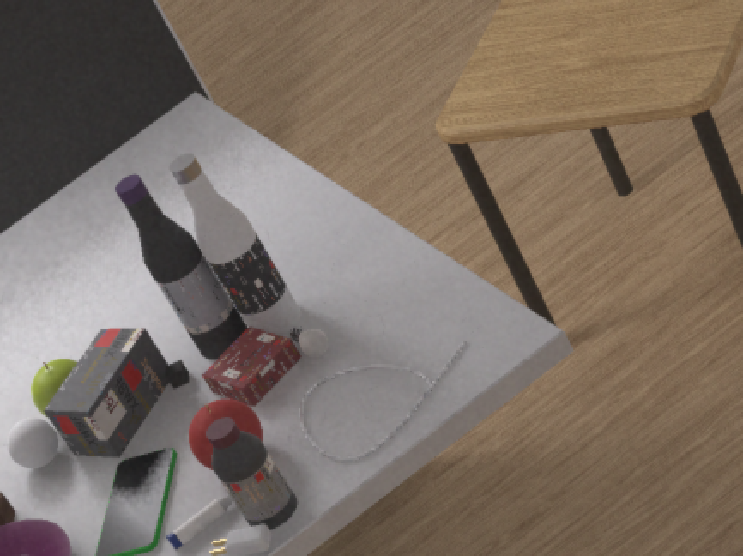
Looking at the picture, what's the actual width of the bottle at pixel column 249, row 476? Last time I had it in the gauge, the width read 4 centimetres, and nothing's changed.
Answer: 4 centimetres.
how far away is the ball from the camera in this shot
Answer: 163 centimetres.
